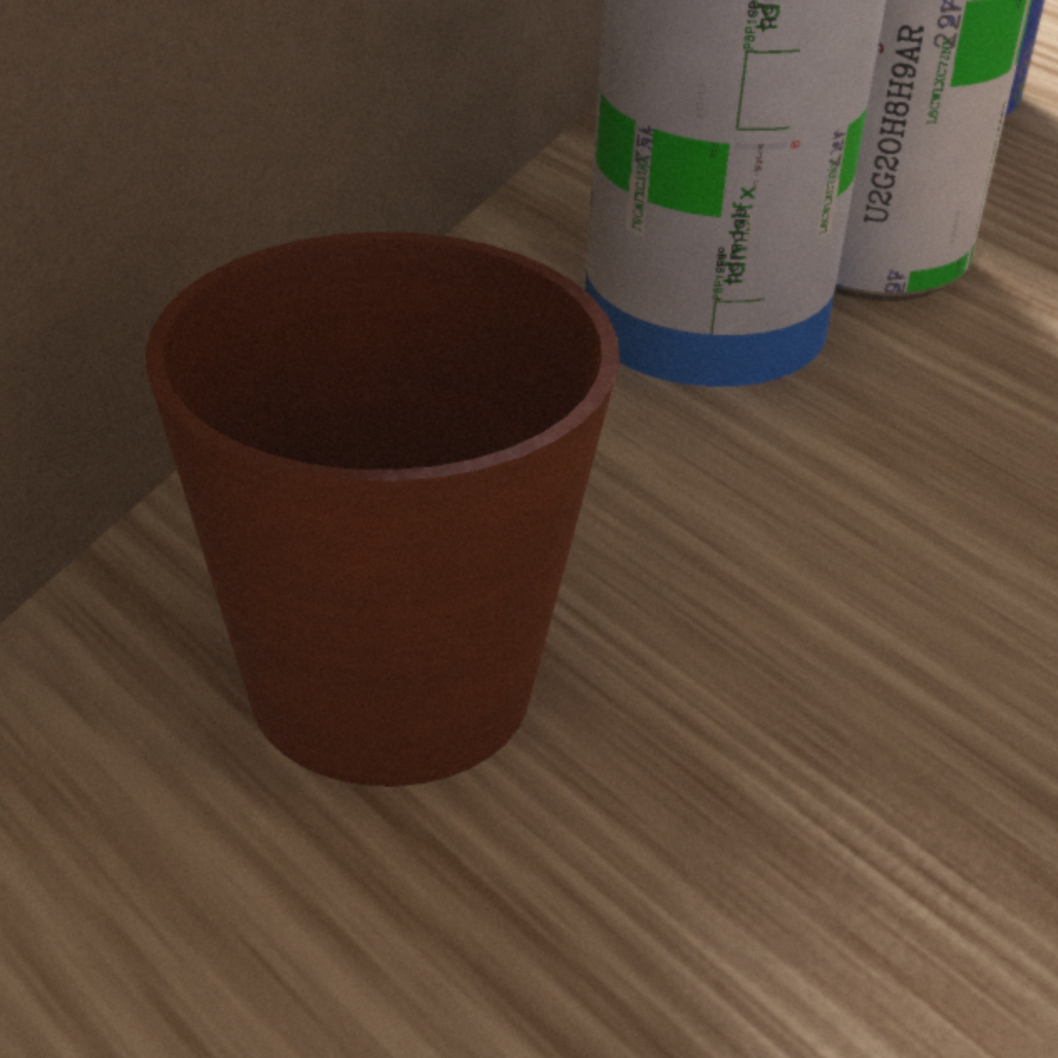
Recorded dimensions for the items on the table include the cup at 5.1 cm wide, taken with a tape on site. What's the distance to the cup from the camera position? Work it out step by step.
Actual size ≈ 5.1 cm (from the question)
Edges: (171, 448), (567, 553)
Size in the image = √((567 - 171)² + (553 - 448)²) = 410 px
Focal length ≈ 1720 px
Depth = focal length · actual size / size in the image = 1720 · 5.1 / 410 = 21.4 cm
